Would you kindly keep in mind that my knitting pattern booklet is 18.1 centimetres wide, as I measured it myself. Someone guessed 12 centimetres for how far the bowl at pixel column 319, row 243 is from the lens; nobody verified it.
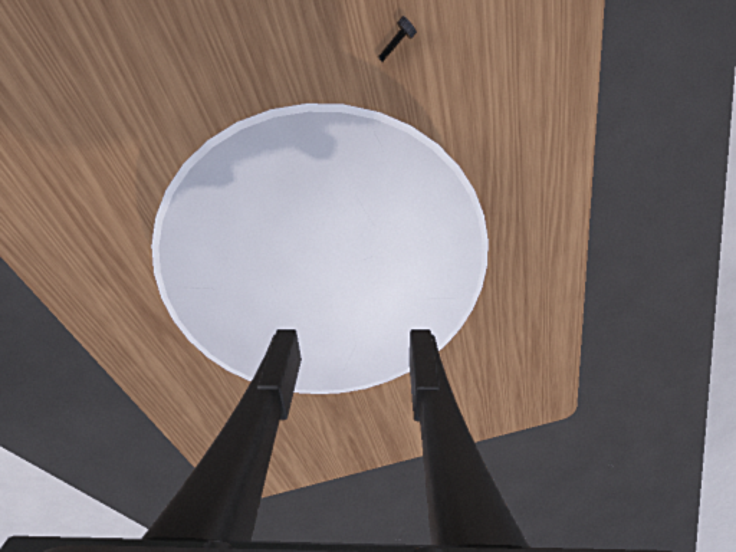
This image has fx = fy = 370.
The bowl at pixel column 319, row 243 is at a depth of 22.6 centimetres.
